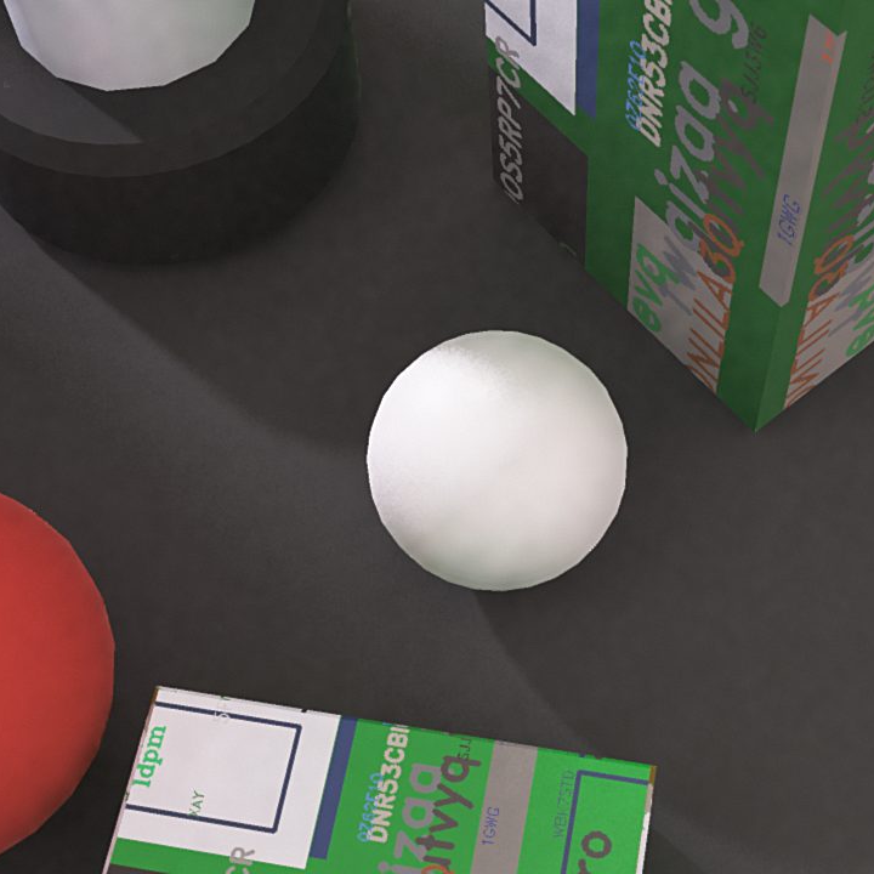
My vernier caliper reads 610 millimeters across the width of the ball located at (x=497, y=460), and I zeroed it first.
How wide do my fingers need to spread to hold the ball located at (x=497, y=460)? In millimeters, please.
About 42 millimeters, going by the photo. Is 610 millimeters a typo?
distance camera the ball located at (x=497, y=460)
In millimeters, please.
Roughly 266 millimeters.
